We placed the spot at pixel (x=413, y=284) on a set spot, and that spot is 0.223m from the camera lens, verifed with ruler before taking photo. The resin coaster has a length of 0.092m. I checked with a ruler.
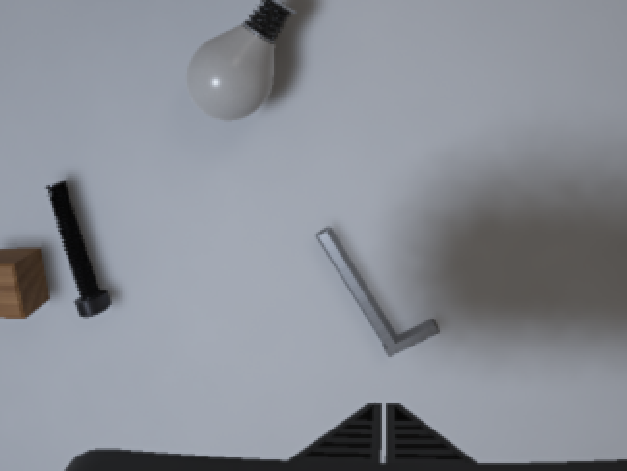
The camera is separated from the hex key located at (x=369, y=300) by 0.221m.
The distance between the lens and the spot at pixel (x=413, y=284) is 0.223m.
